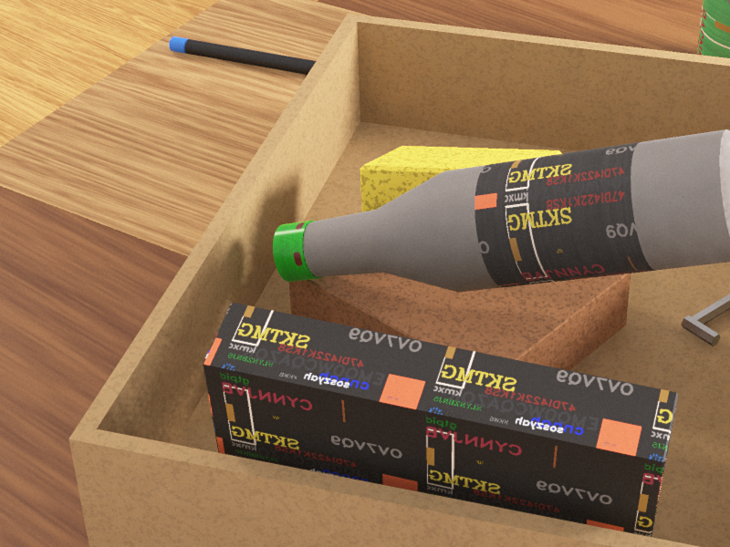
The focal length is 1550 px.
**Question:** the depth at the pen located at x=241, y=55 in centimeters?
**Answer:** 106.3 centimeters

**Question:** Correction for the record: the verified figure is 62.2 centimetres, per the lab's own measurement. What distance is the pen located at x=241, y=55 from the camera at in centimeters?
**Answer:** 62.2 centimeters

